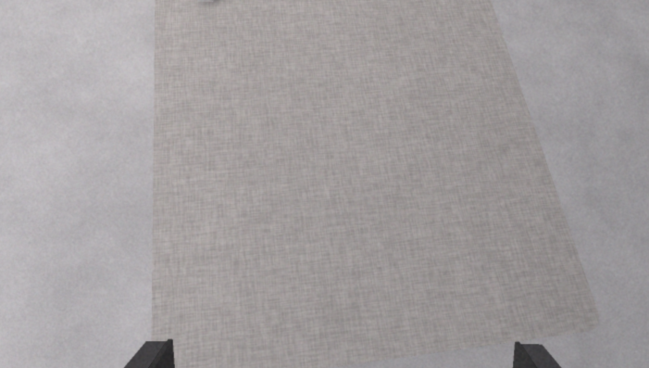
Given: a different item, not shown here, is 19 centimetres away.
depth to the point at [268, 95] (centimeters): 39
